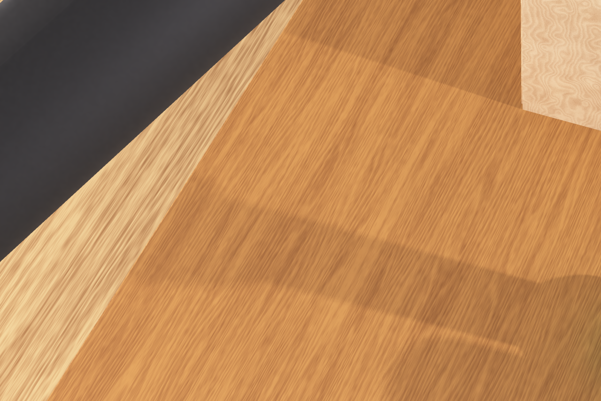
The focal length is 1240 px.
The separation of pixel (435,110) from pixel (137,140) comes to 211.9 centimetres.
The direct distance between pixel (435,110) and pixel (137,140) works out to 211.9 centimetres.
